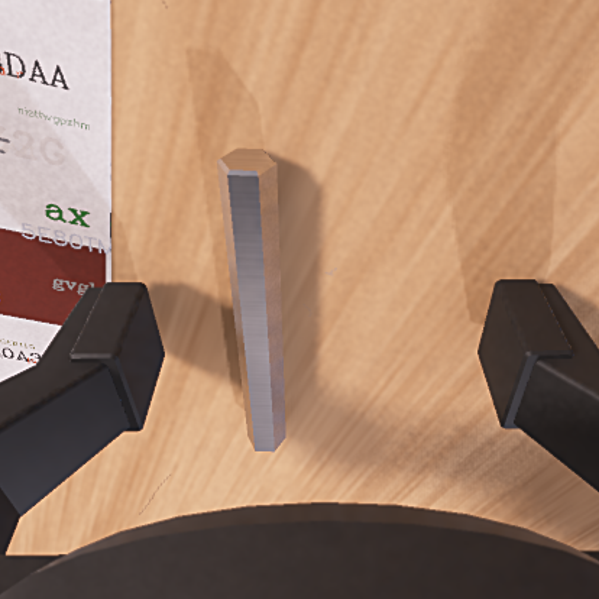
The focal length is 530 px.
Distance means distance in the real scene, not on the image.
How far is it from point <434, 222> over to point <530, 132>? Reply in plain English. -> My estimate is 2.2 cm.
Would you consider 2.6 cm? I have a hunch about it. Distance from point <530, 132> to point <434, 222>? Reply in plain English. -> Roughly 2.2 cm in a straight line.
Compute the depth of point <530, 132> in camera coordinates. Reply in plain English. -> It's roughly 8.1 cm from the lens.
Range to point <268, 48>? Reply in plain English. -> Looks like 7.6 cm.
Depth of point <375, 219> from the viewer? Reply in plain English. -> Depth: 9.5 cm.
